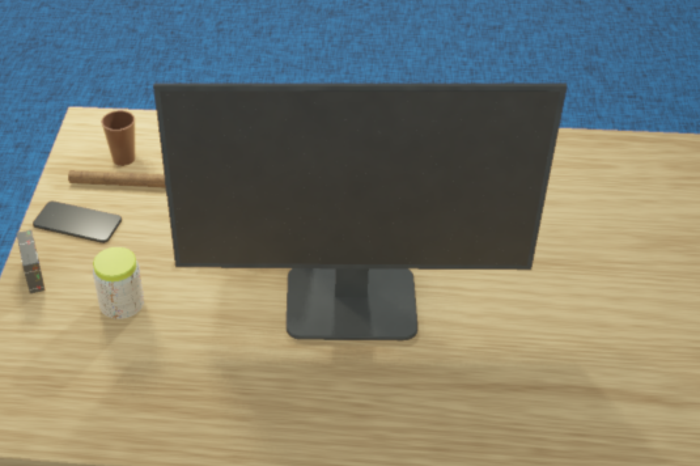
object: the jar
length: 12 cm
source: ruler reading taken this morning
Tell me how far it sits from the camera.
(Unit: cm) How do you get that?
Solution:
True size ≈ 12.0 cm (given)
Opposite edges: (112, 247), (123, 317)
Size in the image = √((123 − 112)² + (317 − 247)²) = 71 px
Focal length ≈ 1080 px
Depth = focal length × true size ÷ size in the image = 1080 × 12.0 ÷ 71 = 182.5 cm
